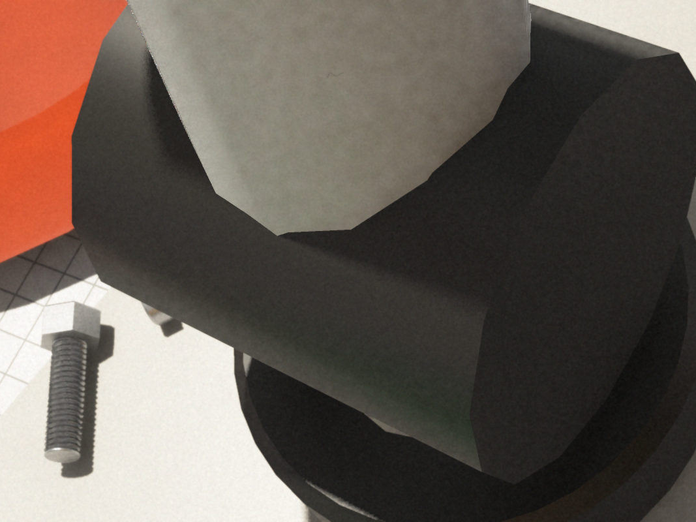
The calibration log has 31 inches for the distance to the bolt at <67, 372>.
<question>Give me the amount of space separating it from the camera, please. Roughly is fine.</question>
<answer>31 inches</answer>
